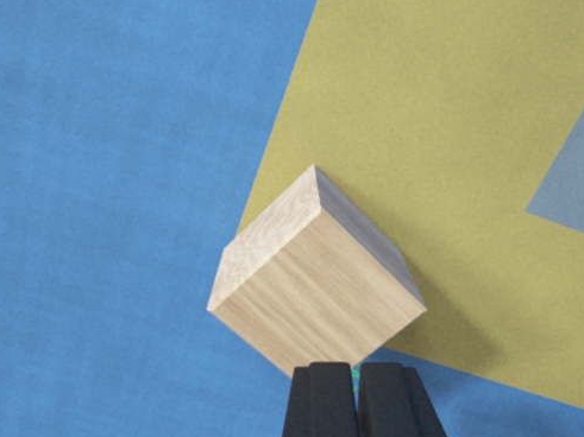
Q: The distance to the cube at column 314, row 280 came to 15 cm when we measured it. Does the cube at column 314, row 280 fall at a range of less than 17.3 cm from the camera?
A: Yes.
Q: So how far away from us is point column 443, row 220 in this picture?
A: Roughly 19.4 cm.
